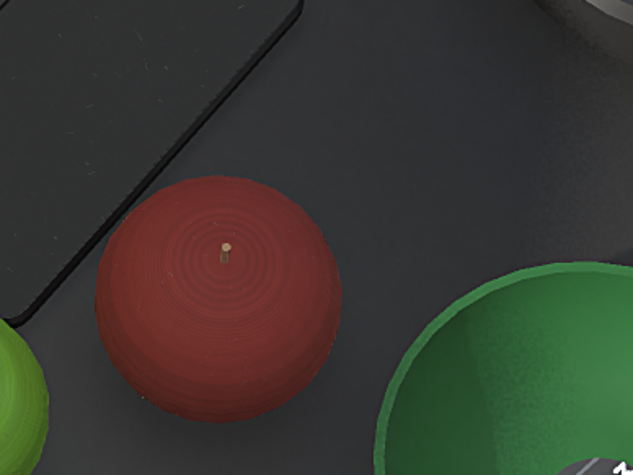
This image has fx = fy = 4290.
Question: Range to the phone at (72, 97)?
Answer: Roughly 1.31 m.

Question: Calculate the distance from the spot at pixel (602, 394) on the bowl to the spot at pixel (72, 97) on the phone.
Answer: That's roughly 0.18 m.

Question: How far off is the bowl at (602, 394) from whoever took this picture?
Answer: About 1.3 m.

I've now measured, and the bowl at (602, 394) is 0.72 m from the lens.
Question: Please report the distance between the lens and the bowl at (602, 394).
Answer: 0.72 m, going by the figure you gave.

